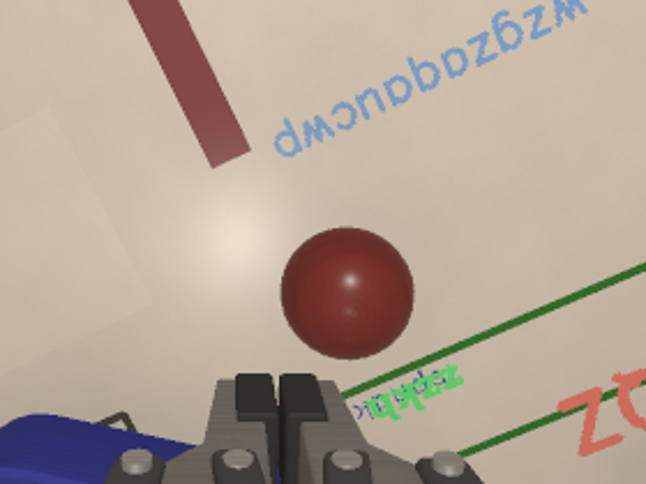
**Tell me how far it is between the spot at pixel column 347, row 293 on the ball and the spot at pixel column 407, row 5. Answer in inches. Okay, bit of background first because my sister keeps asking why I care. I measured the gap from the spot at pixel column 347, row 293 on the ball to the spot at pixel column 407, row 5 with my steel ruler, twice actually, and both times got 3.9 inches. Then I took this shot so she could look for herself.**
3.9 inches

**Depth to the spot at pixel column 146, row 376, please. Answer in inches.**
10.3 inches

